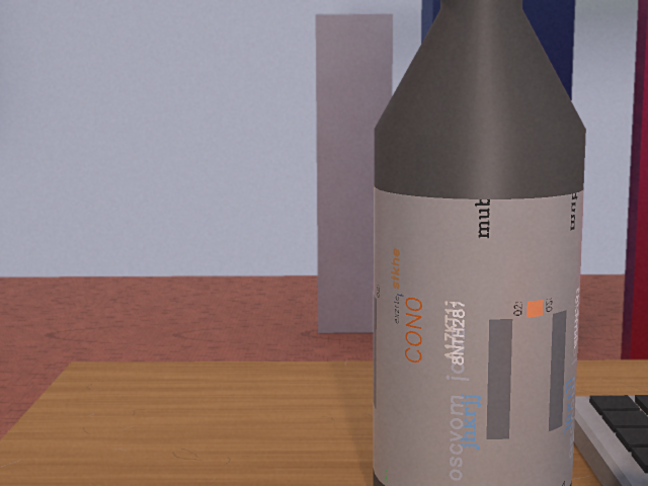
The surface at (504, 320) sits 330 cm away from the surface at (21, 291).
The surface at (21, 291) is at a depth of 333 cm.
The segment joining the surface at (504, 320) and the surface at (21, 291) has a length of 330 cm.
